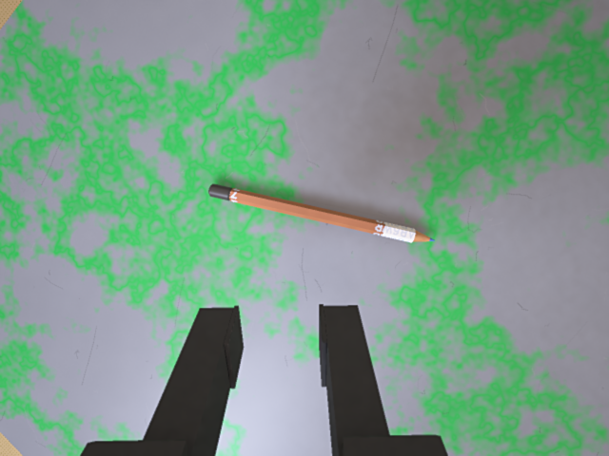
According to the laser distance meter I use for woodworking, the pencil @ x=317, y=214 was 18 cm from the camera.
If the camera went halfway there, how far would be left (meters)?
That would be 0.09m.
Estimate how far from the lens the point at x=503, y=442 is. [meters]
0.187m from the camera.
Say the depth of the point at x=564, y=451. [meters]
The depth is 0.183m.
